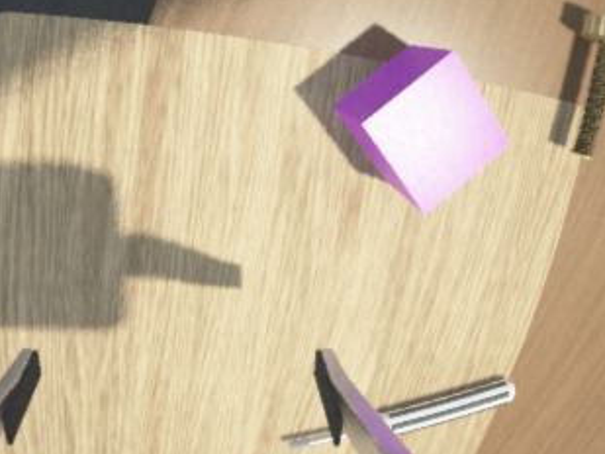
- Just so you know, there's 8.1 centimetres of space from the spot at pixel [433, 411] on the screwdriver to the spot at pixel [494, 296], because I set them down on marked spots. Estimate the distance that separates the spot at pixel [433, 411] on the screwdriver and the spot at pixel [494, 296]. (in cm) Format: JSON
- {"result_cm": 8.1}
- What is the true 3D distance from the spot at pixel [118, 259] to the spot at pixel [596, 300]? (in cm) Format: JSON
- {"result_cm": 31.3}
